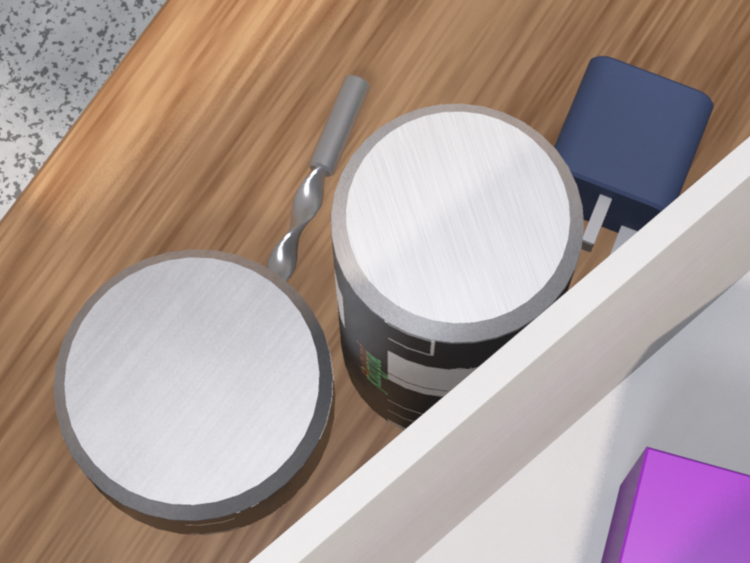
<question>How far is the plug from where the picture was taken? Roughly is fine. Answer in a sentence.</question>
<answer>Seen from the camera, the plug lies at a depth of 55 centimeters.</answer>
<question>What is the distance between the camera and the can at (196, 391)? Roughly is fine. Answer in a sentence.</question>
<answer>The distance between the lens and the can at (196, 391) is 53 centimeters.</answer>
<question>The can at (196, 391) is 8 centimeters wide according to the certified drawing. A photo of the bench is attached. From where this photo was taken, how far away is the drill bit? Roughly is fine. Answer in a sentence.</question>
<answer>The camera is separated from the drill bit by 55 centimeters.</answer>
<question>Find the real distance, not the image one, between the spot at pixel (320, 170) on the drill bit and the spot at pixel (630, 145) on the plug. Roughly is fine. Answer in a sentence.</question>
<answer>Measured in 3D, the distance from the spot at pixel (320, 170) on the drill bit to the spot at pixel (630, 145) on the plug is 10 centimeters.</answer>
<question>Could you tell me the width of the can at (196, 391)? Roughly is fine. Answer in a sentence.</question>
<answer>The physical width of the can at (196, 391) comes out to 8 centimeters.</answer>
